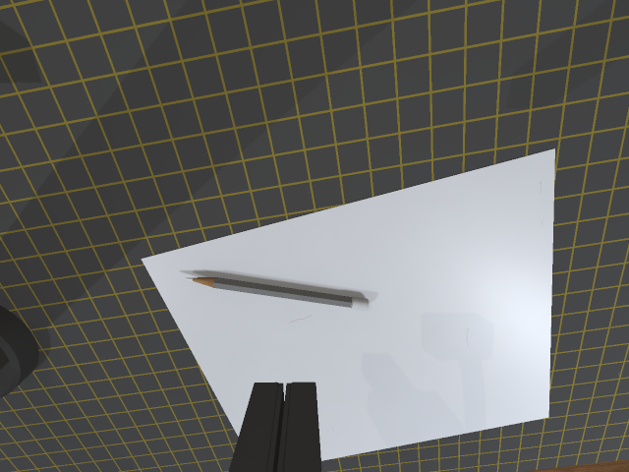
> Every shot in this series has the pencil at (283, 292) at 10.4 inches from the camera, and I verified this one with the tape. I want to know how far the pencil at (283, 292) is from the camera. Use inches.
10.4 inches
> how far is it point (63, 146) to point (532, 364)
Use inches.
18.1 inches
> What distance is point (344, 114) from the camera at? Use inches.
8.7 inches
